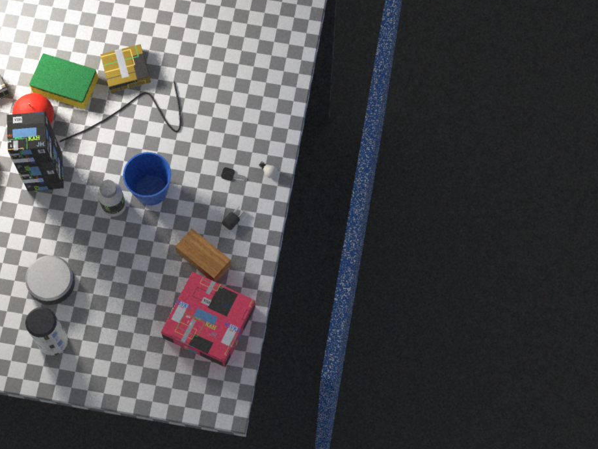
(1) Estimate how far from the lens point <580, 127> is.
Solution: The depth is 3.51 metres.
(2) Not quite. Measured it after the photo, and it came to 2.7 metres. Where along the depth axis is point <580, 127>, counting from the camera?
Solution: Using the given value, 2.7 metres.
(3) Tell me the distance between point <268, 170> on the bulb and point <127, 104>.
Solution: 0.23 metres
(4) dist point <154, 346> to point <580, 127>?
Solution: 1.12 metres
